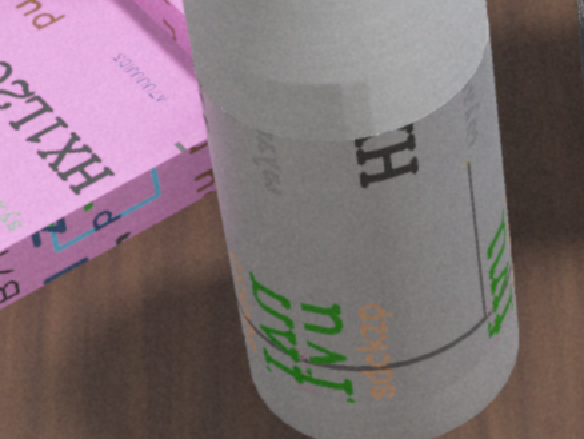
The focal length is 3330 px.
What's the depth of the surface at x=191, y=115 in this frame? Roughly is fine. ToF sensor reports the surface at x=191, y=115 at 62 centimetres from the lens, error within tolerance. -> 62 centimetres
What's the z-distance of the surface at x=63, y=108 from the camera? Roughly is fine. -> 63 centimetres
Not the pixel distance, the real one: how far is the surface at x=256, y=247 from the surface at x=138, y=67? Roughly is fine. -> 10 centimetres
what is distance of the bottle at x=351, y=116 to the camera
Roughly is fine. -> 51 centimetres
